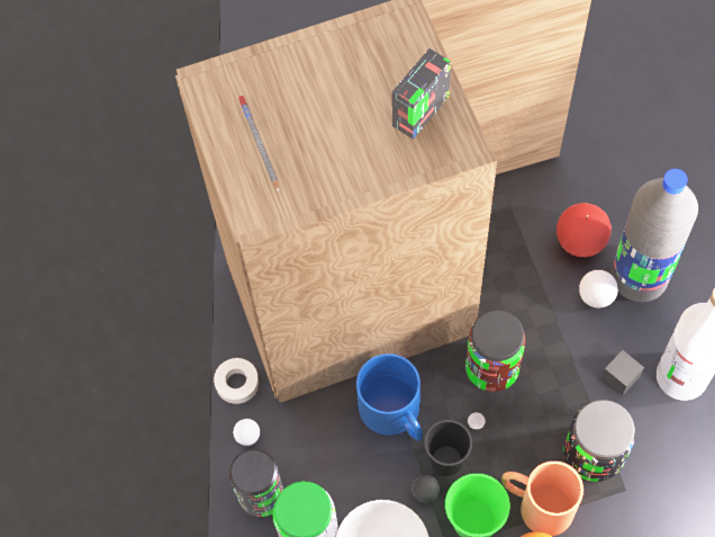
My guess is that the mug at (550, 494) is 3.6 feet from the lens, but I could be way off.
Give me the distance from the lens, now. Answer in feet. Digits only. 6.5
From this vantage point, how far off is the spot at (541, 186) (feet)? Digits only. 7.2
